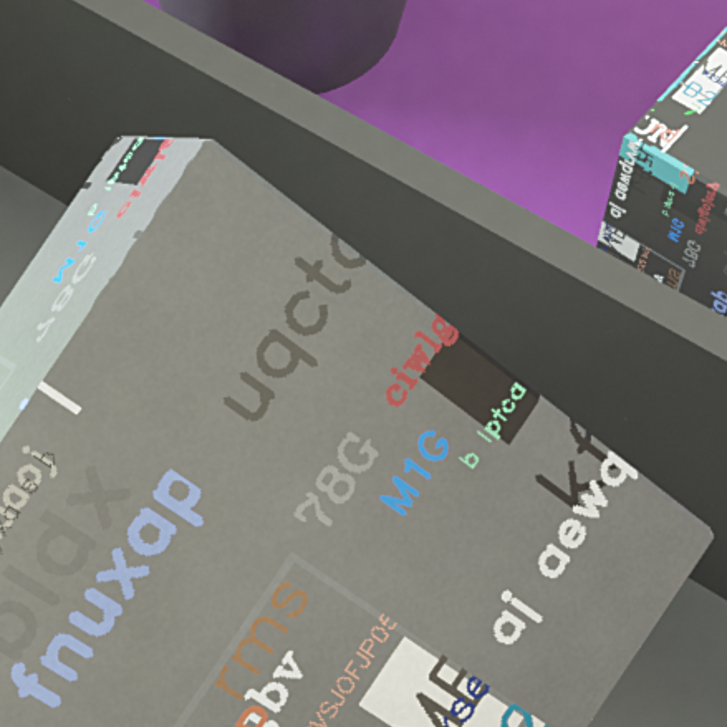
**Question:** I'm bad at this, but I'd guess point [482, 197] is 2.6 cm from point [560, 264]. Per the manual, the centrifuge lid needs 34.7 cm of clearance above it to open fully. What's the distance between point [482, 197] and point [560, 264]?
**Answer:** 2 cm

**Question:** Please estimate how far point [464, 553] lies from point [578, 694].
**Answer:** 2.6 cm

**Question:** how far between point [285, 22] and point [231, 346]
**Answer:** 21.7 cm

